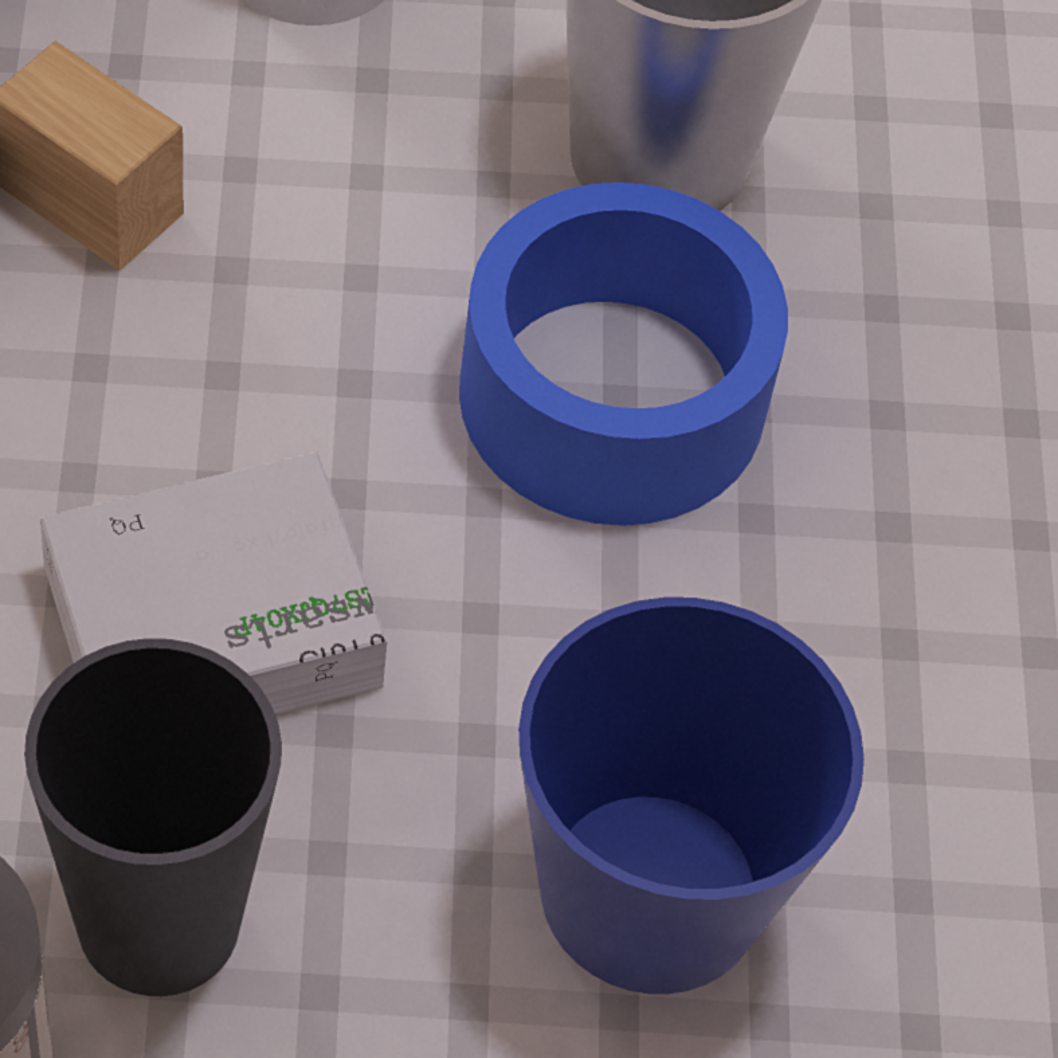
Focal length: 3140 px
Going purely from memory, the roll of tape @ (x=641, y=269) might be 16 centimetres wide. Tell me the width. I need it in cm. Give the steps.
Distance ≈ 95.8 cm
Endpoints: (467, 319), (772, 387)
Size in pixels = √((772 − 467)² + (387 − 319)²) = 312 px
True size = distance × size in pixels ÷ focal length = 95.8 × 312 ÷ 3140 = 9.5 cm
